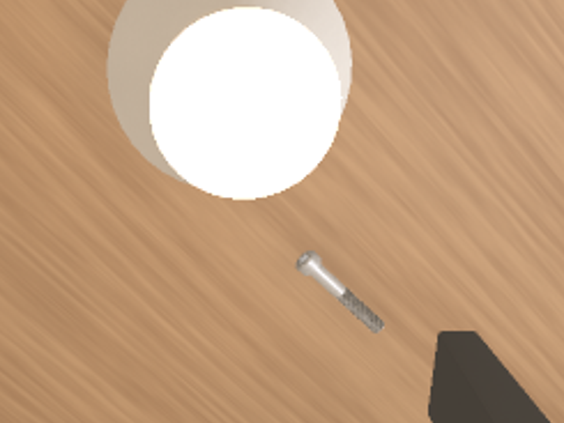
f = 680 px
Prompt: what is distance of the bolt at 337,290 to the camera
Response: Roughly 26.2 centimetres

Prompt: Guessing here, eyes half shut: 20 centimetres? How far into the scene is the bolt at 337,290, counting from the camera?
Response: Roughly 26.2 centimetres

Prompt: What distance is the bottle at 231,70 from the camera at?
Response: Roughly 10.4 centimetres

